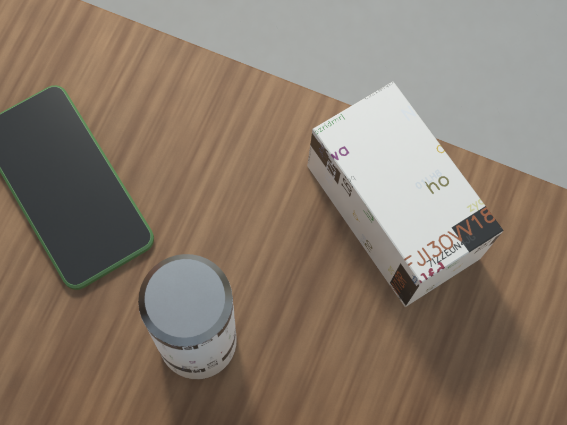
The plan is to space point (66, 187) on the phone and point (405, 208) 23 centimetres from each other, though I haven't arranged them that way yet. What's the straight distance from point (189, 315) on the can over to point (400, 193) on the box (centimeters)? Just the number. 17.2
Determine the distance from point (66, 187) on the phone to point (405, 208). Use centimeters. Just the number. 24.2
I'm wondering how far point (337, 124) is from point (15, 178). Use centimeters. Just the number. 23.5
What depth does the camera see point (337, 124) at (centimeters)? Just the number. 65.7
